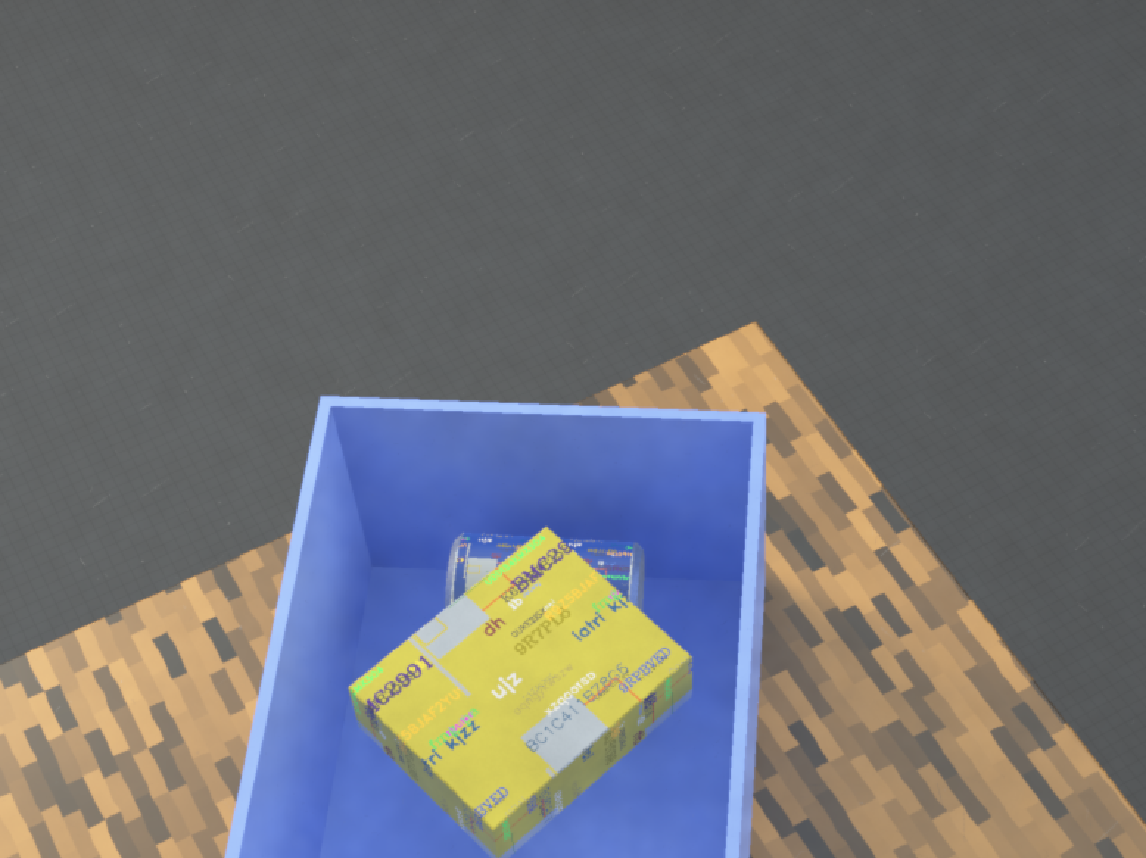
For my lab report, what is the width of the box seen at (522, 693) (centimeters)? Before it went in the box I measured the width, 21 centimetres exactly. 21 centimetres wide.
